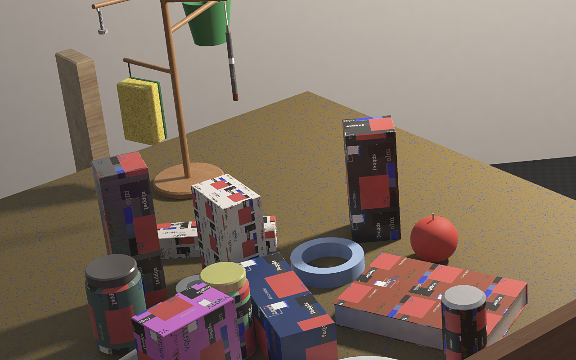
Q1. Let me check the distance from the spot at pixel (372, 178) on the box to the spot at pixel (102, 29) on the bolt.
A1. 0.47 m

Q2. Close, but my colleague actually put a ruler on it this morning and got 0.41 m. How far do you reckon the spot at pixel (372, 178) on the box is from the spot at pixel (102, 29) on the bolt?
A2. 0.41 m

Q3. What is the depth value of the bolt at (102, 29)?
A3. 1.55 m

